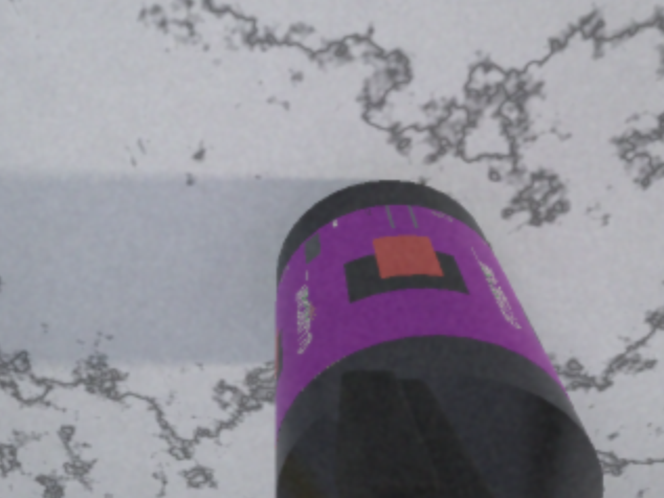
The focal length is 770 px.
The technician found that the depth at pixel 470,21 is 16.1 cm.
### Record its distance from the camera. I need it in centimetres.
16.1

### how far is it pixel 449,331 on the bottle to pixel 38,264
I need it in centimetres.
10.6

